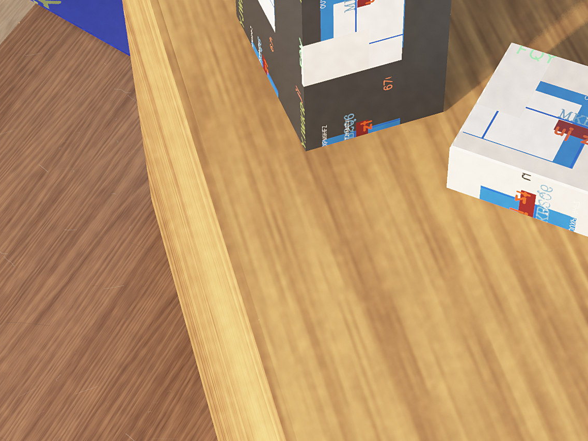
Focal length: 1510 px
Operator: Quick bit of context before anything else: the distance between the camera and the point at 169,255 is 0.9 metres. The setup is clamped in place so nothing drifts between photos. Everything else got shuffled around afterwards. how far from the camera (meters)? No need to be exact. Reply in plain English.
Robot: Along the camera's viewing axis, the point at 169,255 is 0.9 metres out.
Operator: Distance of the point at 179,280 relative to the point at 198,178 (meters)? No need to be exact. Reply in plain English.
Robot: Going straight from the point at 198,178 to the point at 179,280 covers 0.25 metres.
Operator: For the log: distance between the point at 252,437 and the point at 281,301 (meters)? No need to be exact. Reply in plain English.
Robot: The straight-line distance between the point at 252,437 and the point at 281,301 is 0.1 metres.
